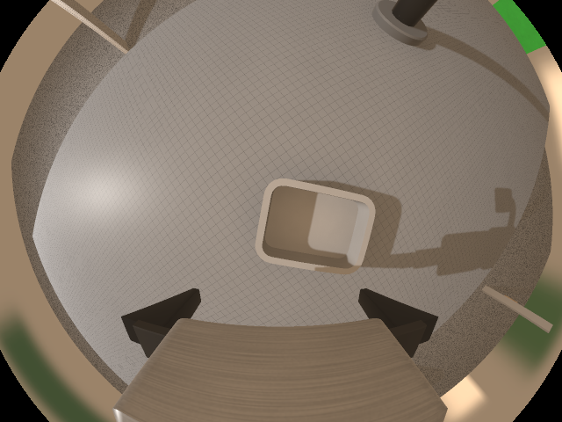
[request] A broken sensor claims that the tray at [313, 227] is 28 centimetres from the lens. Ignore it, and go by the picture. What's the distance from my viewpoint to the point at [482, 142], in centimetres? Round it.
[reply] 18 centimetres
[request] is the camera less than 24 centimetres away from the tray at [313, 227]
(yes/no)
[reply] Yes
